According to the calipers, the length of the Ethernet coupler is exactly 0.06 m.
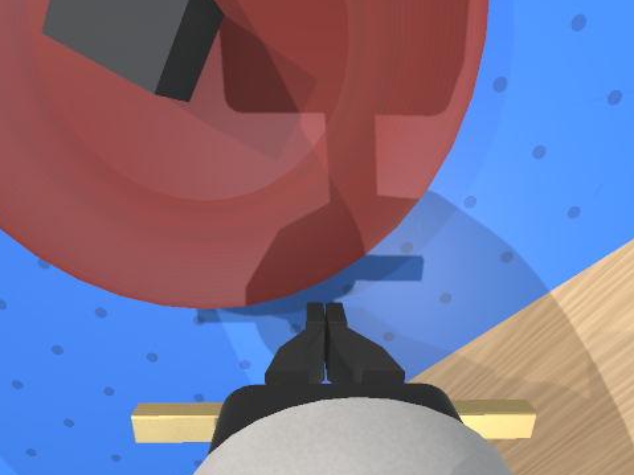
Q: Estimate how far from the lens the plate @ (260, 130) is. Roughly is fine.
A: 0.13 m
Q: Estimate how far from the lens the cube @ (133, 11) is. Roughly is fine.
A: 0.09 m
